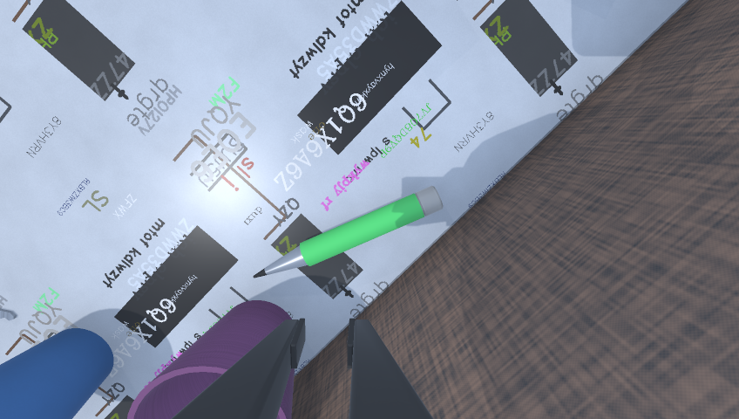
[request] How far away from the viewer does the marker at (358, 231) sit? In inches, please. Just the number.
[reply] 9.1
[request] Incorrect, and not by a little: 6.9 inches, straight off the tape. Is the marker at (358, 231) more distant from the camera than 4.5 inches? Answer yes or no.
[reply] yes
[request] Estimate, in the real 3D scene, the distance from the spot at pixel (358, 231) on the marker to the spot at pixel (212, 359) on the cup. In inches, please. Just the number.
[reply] 3.2
